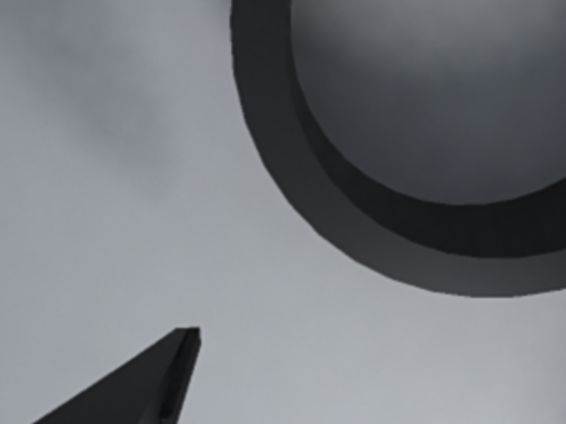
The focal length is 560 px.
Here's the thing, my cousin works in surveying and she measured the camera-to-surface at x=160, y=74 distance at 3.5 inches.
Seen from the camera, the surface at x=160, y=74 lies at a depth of 3.5 inches.
